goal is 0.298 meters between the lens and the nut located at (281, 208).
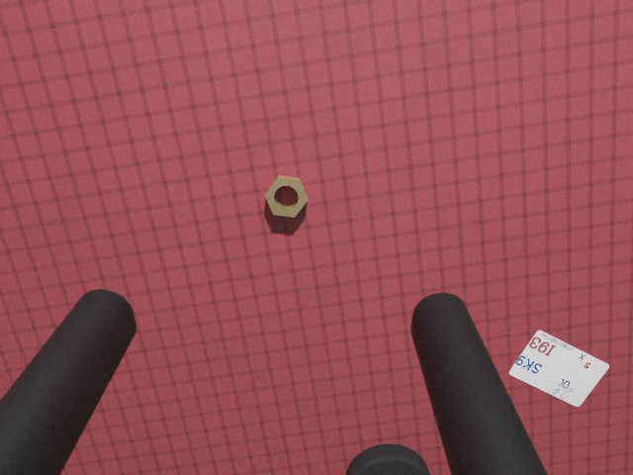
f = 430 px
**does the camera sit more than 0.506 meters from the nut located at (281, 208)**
No.

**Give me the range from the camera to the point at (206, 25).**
Roughly 0.348 meters.

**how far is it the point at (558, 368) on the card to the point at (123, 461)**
Roughly 0.455 meters.

